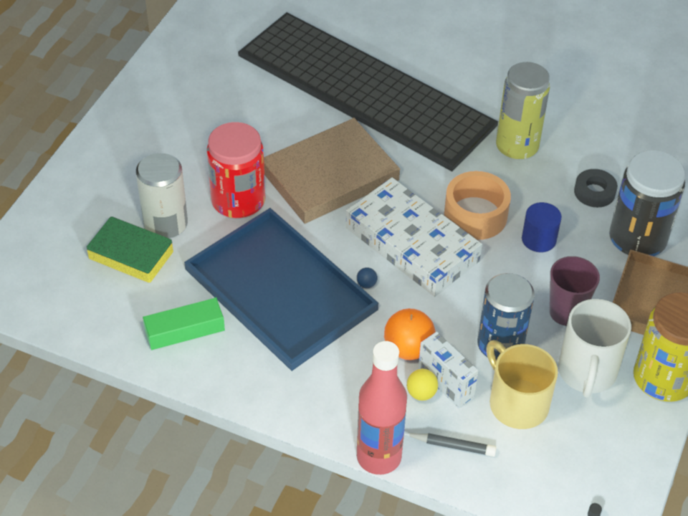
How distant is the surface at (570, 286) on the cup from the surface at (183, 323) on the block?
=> 0.55 metres.
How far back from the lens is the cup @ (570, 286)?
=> 1.92 metres.
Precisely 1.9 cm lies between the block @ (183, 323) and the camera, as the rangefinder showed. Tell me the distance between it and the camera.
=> I think there's been a mix-up: it looks like 1.86 metres, not 1.9 cm.
